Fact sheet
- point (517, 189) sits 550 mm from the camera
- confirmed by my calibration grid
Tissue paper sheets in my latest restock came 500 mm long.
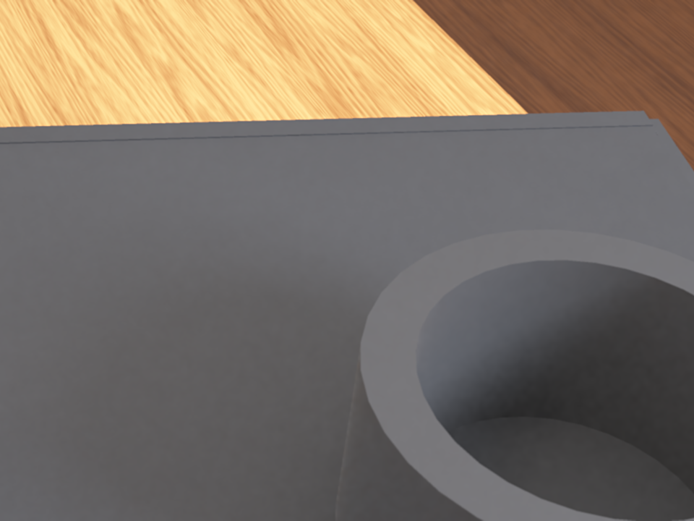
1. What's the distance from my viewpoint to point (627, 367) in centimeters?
43.4 cm.
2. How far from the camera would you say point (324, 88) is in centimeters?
98.1 cm.
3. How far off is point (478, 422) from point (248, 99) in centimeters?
54.4 cm.
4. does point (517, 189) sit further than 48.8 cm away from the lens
Yes.
